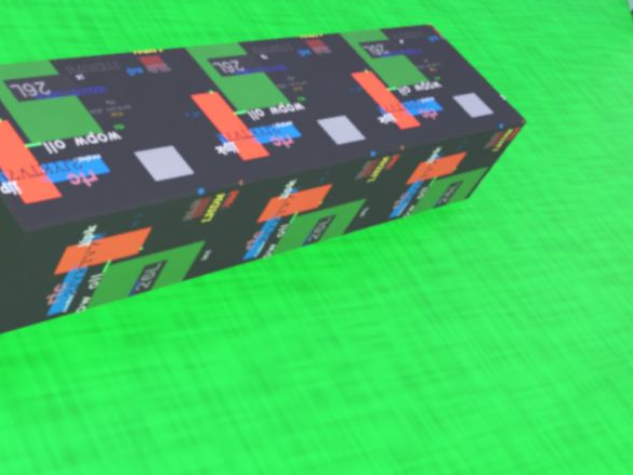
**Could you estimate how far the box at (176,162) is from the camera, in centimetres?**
approximately 26.4 cm

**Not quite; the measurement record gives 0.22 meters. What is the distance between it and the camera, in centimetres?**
22 cm

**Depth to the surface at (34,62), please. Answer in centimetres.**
approximately 22.1 cm

